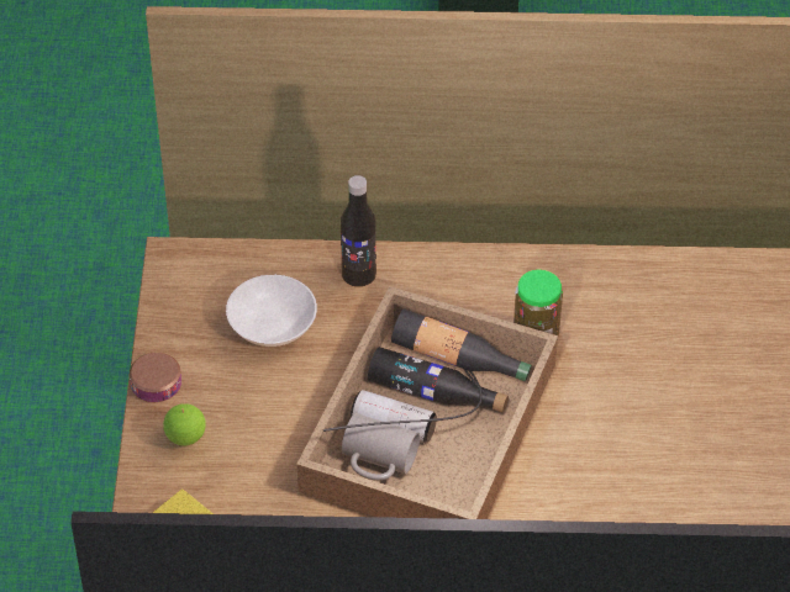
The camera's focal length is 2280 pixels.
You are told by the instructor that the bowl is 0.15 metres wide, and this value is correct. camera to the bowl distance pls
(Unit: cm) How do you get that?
Real span = 15.0 cm (as stated)
Endpoints: (226, 310), (315, 310)
Span in the image = 315 - 226 = 89 px
Depth = focal length * real span / span in the image = 2280 * 15.0 / 89 = 384.3 cm
